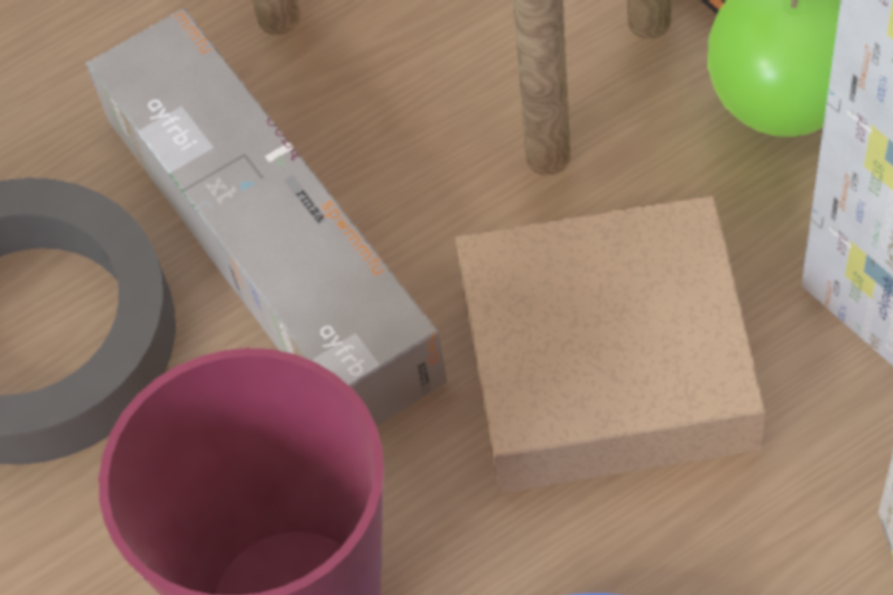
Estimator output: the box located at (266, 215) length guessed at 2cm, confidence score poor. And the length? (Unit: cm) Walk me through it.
Depth: about 77.9 cm
Opposite edges: (124, 42), (408, 404)
Size in the image = sqrt((408 - 124)^2 + (404 - 42)^2) = 460 px
Focal length: about 2100 px
Actual size = depth * size in the image / focal length = 77.9 * 460 / 2100 = 17.1 cm
